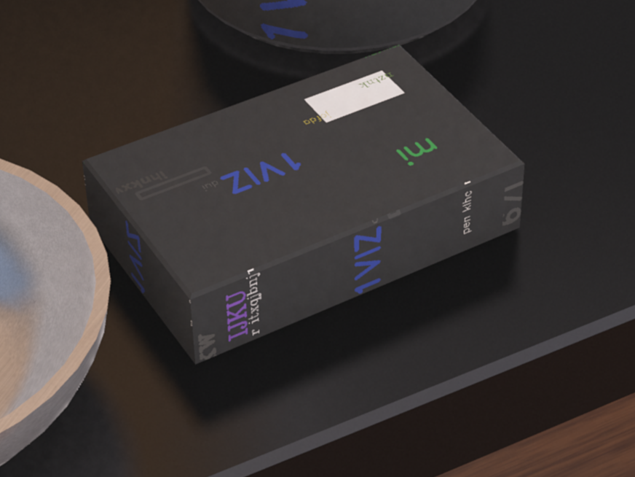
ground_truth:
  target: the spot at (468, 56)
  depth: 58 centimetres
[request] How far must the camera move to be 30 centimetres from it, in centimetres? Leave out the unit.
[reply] 28
